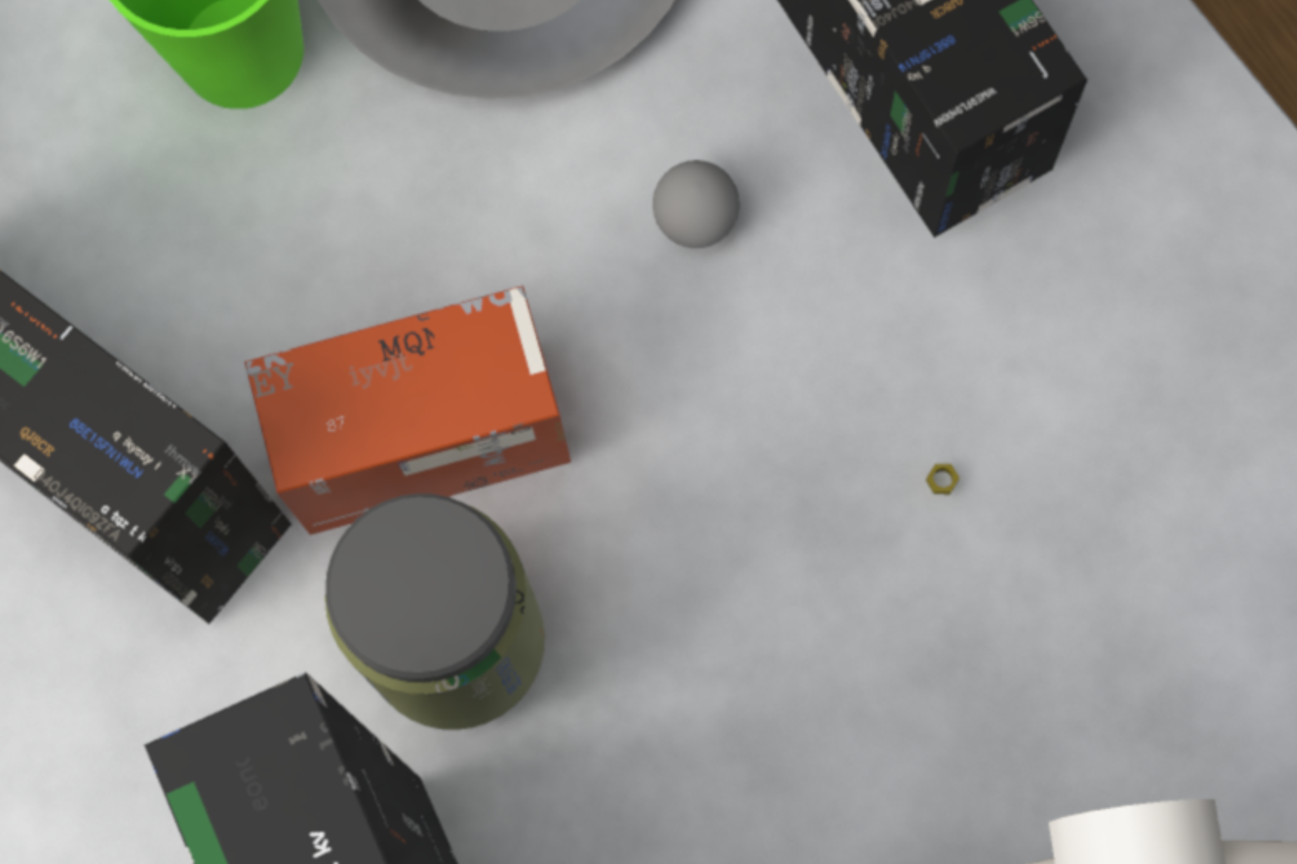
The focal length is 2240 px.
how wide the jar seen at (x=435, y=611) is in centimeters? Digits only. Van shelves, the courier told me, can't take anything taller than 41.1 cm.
7.6
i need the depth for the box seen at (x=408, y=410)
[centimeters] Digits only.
93.4
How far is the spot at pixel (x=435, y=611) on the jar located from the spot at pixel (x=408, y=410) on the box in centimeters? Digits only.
10.9
